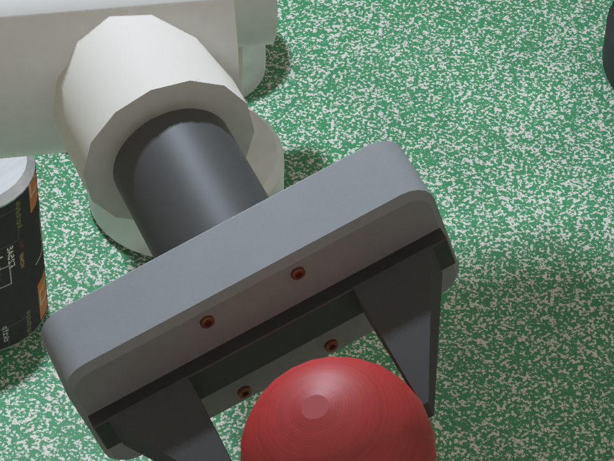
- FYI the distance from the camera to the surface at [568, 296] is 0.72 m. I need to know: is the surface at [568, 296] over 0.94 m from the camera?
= Nope
